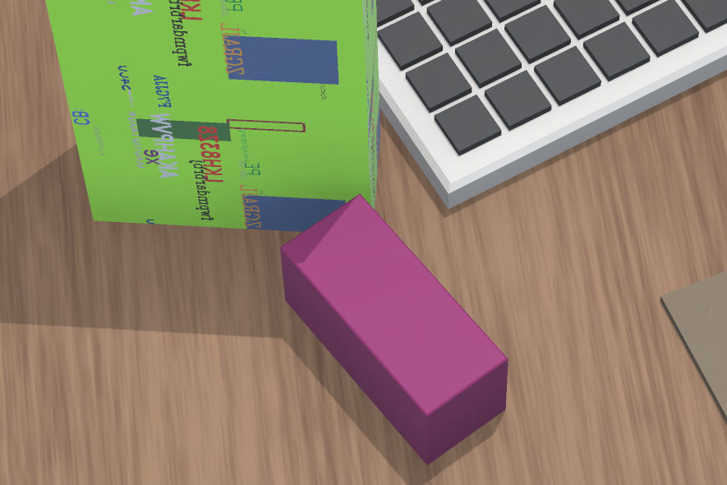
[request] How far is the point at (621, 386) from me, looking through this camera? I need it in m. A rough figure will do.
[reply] 0.85
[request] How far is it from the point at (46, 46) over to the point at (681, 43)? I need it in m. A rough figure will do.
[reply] 0.21
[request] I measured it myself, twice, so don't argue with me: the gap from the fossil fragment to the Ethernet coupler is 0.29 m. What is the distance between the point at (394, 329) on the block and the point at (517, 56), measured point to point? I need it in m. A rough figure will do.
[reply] 0.12
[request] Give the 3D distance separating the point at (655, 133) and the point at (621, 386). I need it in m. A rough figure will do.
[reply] 0.09
